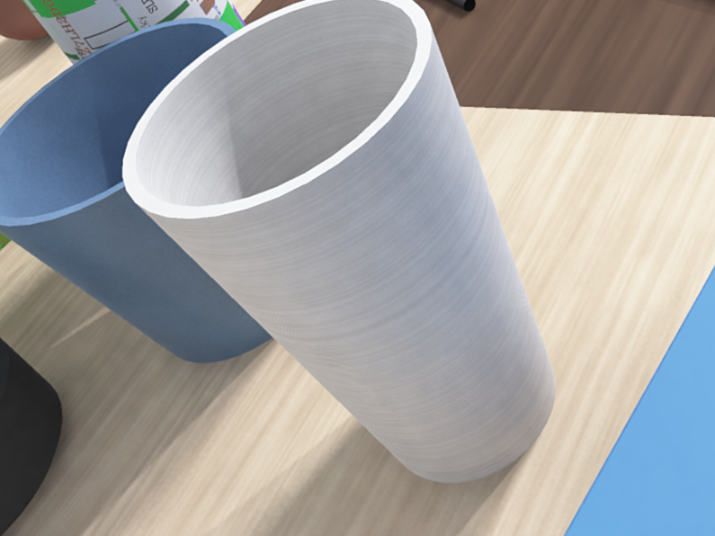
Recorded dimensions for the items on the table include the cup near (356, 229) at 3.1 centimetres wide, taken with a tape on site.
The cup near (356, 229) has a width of 3.1 centimetres.
